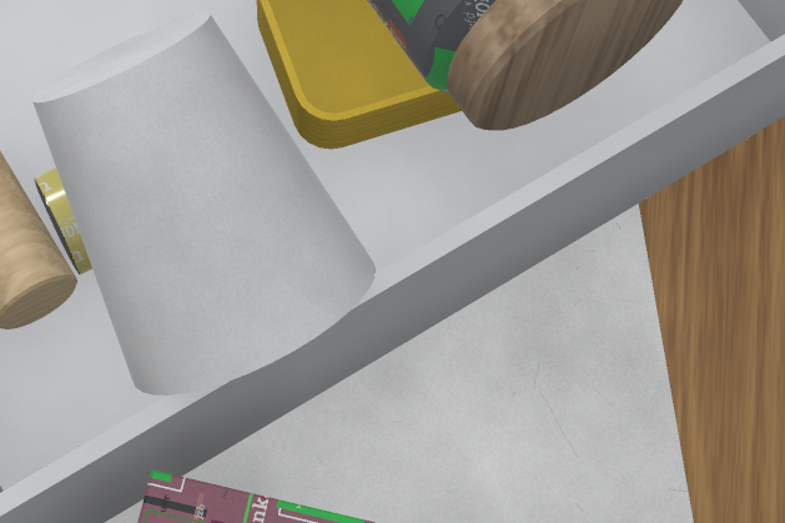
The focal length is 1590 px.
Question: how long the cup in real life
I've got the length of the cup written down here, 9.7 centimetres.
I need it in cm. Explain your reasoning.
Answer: True span ≈ 9.7 cm (as stated)
There's nothing to calculate: the length is 9.7 cm.
